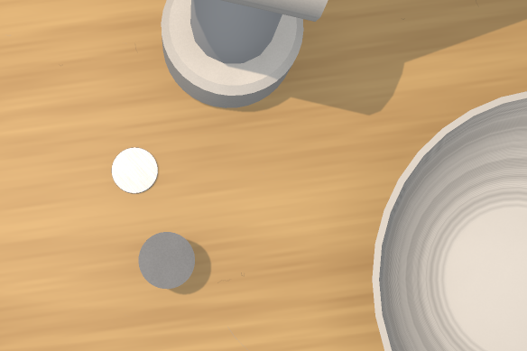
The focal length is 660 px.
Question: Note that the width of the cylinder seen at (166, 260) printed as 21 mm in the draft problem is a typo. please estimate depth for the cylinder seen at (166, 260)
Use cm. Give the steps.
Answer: Actual size: about 2.6 cm
Opposite edges: (138, 260), (194, 260)
Apparent size = 194 - 138 = 56 px
Depth = focal length * actual size / apparent size = 660 * 2.6 / 56 = 30.6 cm
